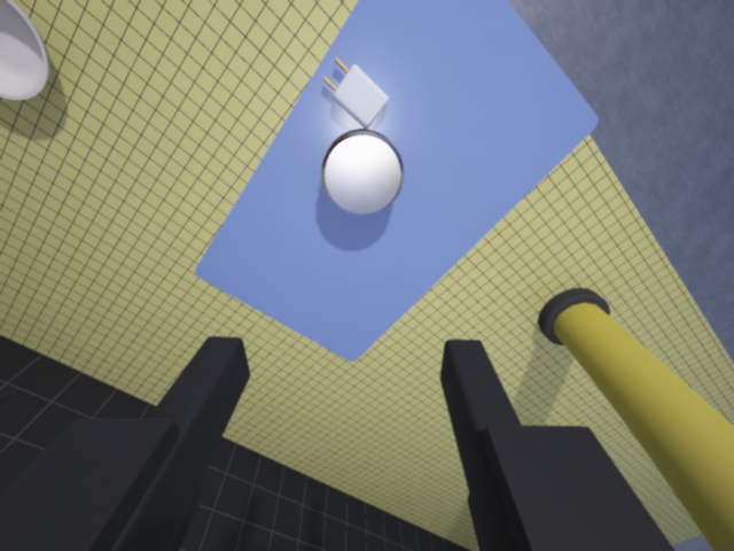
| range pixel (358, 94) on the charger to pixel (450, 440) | 591 millimeters |
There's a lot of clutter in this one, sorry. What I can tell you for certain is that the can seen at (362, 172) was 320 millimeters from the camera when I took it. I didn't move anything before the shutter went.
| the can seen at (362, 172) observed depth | 320 millimeters |
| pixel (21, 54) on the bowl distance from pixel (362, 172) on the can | 331 millimeters |
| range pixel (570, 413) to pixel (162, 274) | 707 millimeters |
